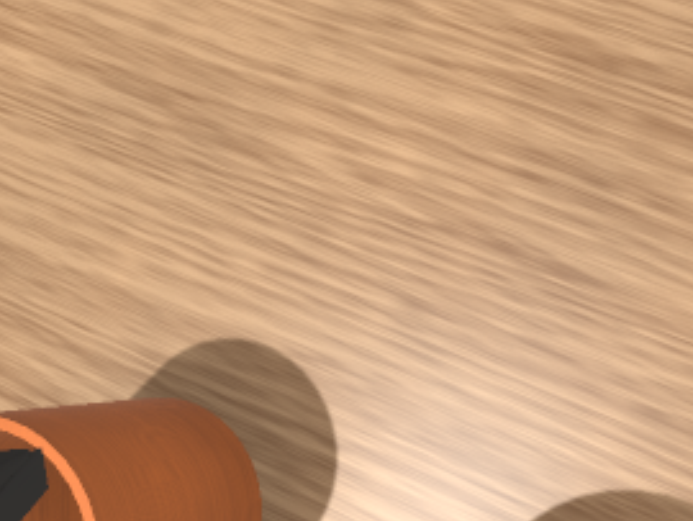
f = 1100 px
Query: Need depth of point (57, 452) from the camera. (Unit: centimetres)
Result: 27.1 cm.
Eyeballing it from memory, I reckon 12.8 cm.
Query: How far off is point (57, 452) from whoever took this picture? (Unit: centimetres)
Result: 27.1 cm.
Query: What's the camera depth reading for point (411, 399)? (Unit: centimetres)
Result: 32.7 cm.
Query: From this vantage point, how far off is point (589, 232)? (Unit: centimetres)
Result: 31 cm.
